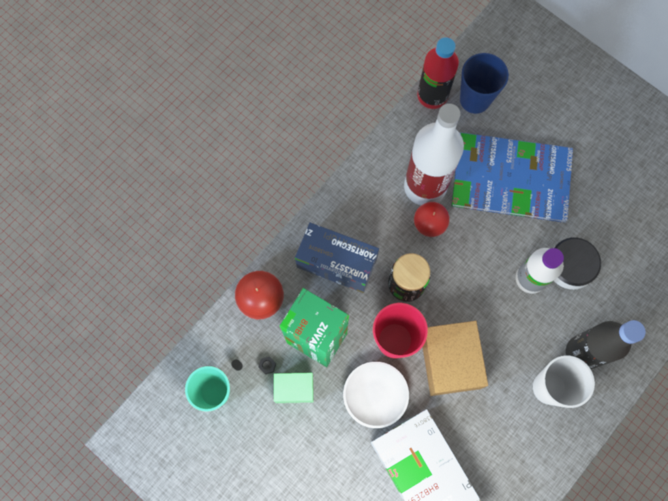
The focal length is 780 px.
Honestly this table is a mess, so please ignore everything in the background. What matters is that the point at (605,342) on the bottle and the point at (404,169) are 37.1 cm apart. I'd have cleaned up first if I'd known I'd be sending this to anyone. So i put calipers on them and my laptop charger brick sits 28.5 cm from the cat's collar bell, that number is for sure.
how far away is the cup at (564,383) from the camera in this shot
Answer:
103.5 cm
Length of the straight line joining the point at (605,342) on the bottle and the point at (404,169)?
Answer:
37.1 cm
